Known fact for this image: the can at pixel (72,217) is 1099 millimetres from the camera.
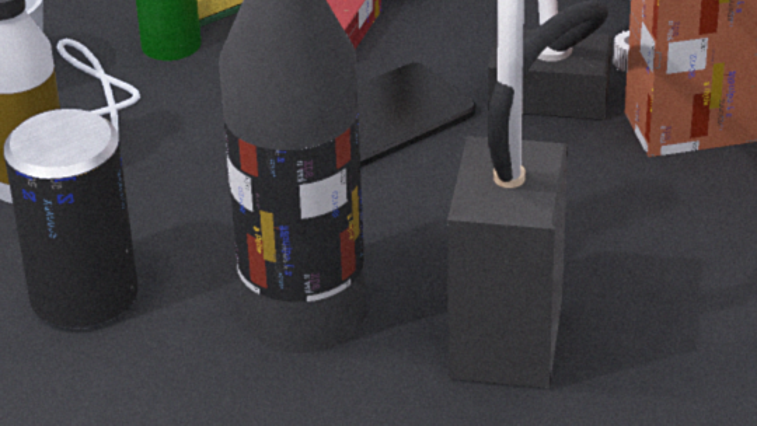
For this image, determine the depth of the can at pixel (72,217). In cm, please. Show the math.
Depth ≈ 109.9 cm, as given
There's nothing to calculate: the depth is 109.9 cm.
